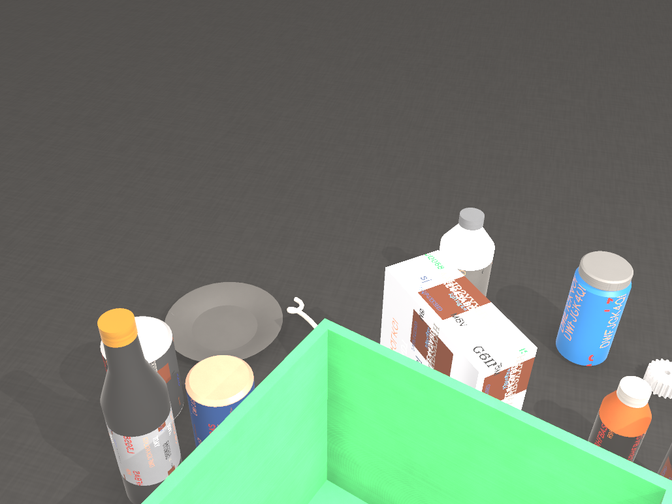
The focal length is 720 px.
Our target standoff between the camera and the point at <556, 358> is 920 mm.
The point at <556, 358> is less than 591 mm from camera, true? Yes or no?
No.

